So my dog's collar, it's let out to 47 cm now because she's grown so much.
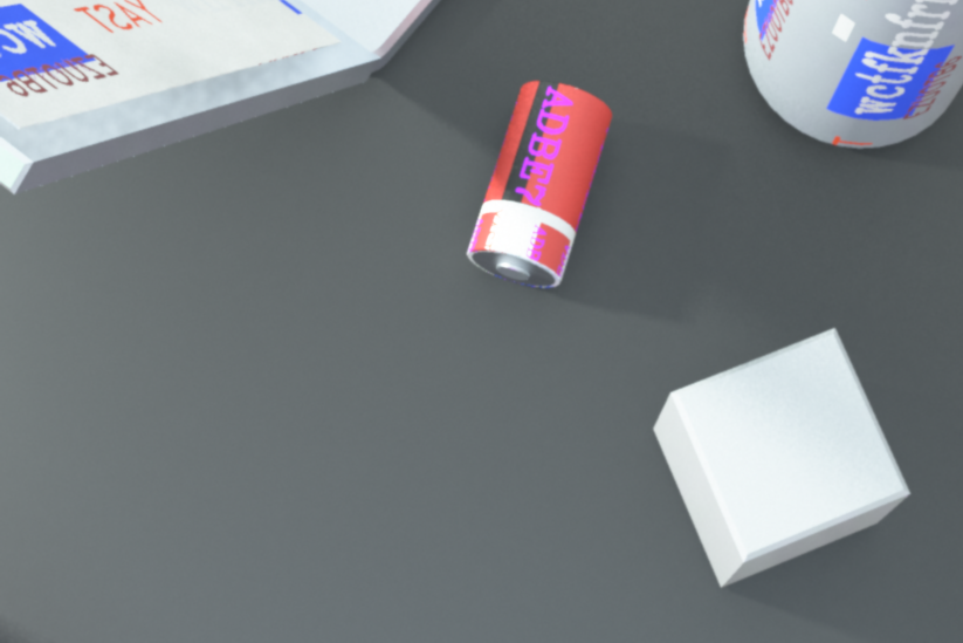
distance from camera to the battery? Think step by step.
Actual size ≈ 2.5 cm
Edge pixels: (495, 168), (585, 198)
Apparent size = √((585 − 495)² + (198 − 168)²) = 95 px
Focal length ≈ 2310 px
Distance = focal length × actual size ÷ apparent size = 2310 × 2.5 ÷ 95 = 60.8 cm
